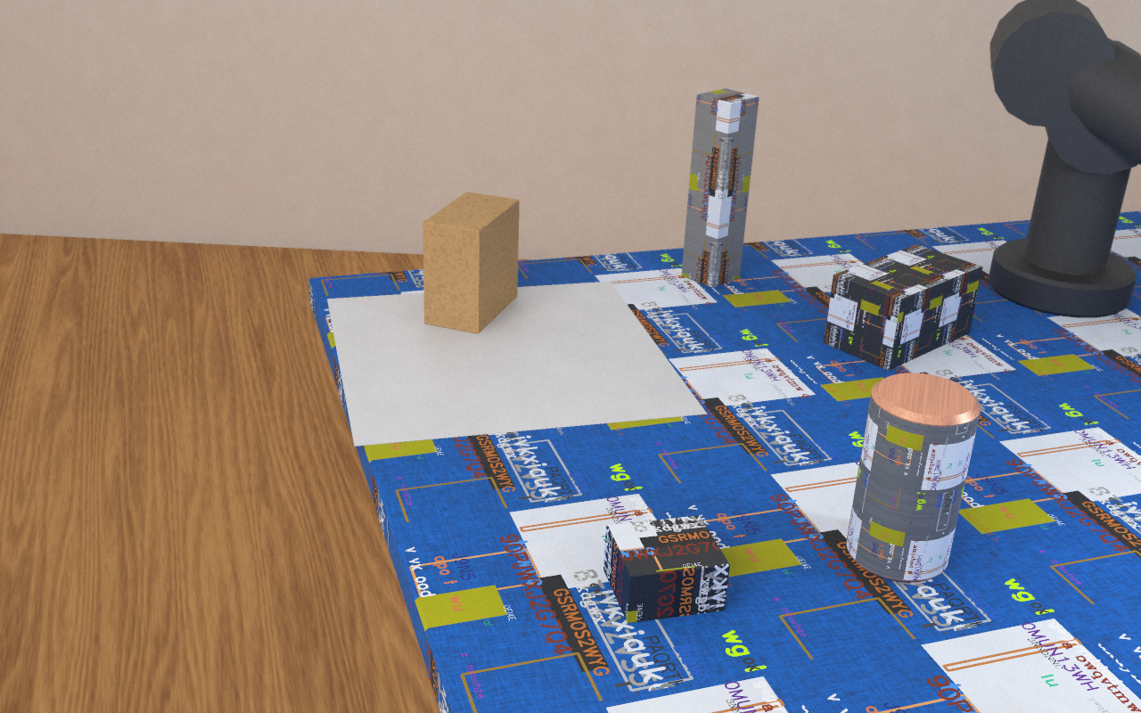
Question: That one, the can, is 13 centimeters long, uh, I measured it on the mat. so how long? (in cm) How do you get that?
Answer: Physical size = 13.0 cm (your figure)
No estimate is needed, so the answer is 13.0 cm.
